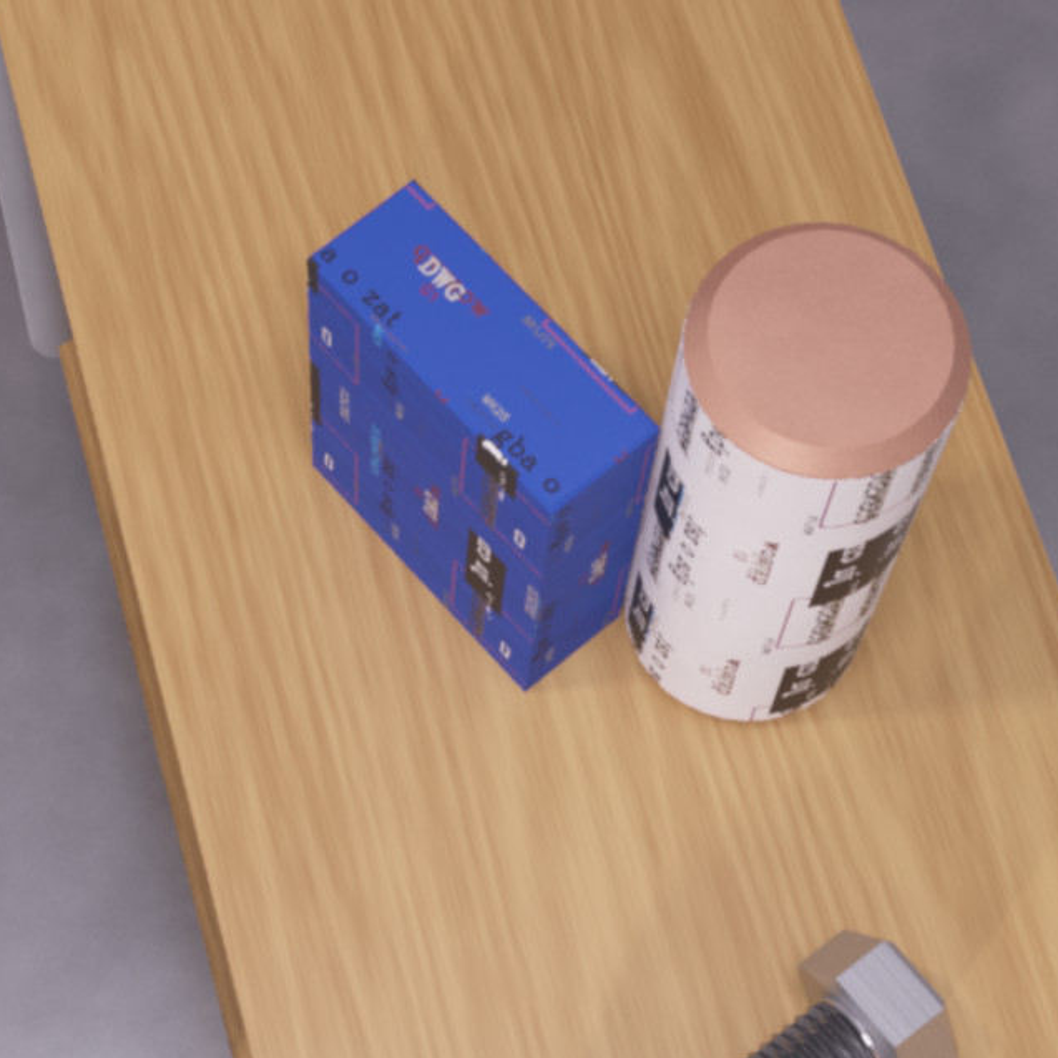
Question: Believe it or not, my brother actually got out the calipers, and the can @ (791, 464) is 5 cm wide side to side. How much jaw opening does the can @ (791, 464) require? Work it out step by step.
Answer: Physical size ≈ 5.0 cm (given)
Answer: 5.0 cm
